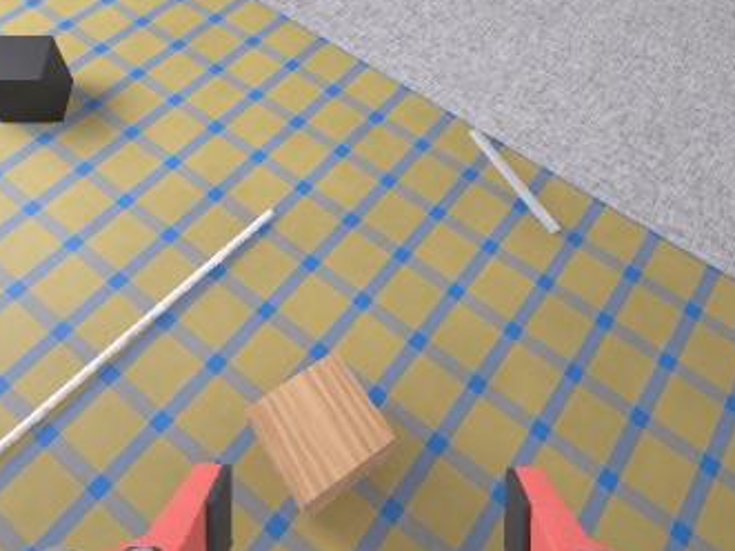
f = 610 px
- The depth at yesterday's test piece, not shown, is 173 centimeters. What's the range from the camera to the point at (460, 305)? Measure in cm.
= 30
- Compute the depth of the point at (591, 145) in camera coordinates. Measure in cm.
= 148
